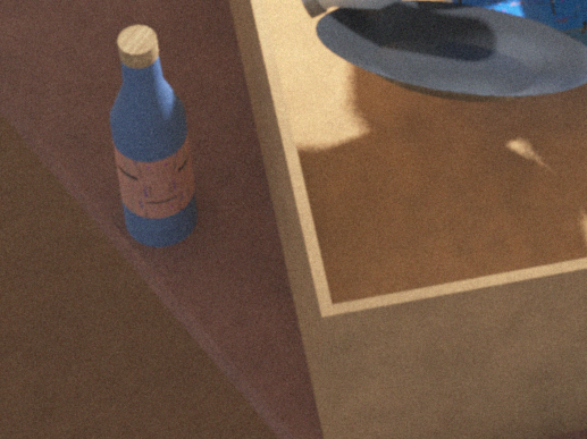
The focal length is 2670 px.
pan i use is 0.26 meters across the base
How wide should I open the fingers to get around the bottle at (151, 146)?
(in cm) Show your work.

Distance ~ 214.1 cm
Edge pixels: (113, 141), (187, 130)
Span in pixels = sqrt((187 - 113)**2 + (141 - 130)**2) = 75 px
Actual span = distance * span in pixels / focal length = 214.1 * 75 / 2670 = 6.0 cm
